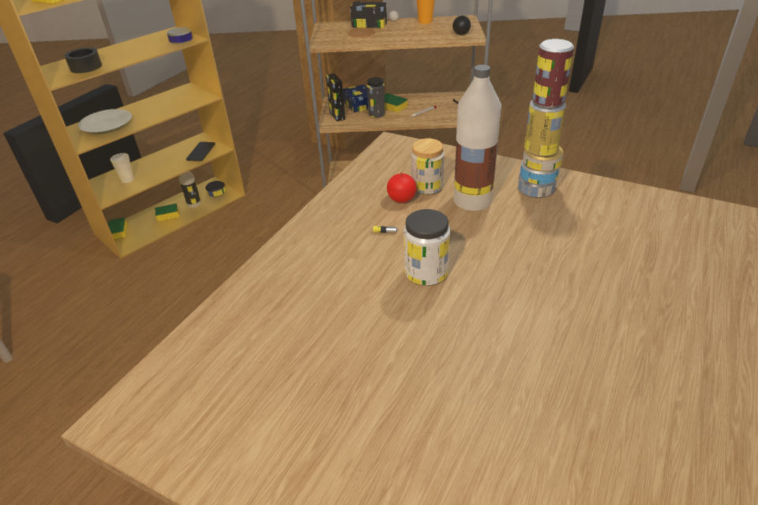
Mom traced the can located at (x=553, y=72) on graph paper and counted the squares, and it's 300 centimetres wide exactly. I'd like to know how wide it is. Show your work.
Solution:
300 centimetres can't be right, so I'll go by the picture.
Distance ≈ 114.6 cm
Endpoints: (536, 71), (568, 75)
Size in the image = √((568 - 536)² + (75 - 71)²) = 32 px
Focal length ≈ 570 px
Real size = distance × size in the image / focal length = 114.6 × 32 / 570 = 6.4 cm
